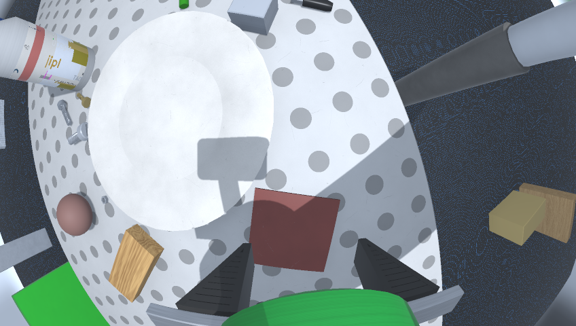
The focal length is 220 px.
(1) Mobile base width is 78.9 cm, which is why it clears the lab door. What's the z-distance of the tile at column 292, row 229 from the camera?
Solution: 20.6 cm.
